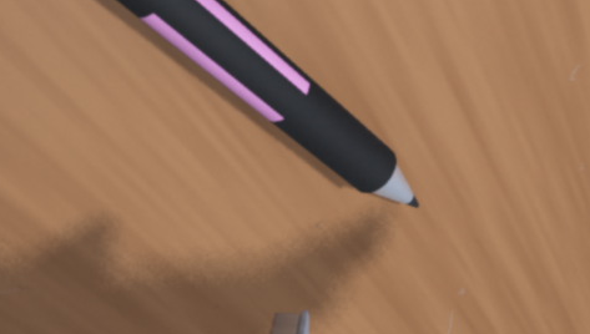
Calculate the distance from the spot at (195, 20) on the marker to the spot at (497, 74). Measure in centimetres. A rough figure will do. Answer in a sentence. That's roughly 9 centimeters.
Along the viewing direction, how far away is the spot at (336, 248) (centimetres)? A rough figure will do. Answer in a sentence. It's 22 centimeters away.
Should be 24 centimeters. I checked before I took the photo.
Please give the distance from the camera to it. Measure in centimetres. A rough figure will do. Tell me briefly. 24 centimeters, as you mentioned.
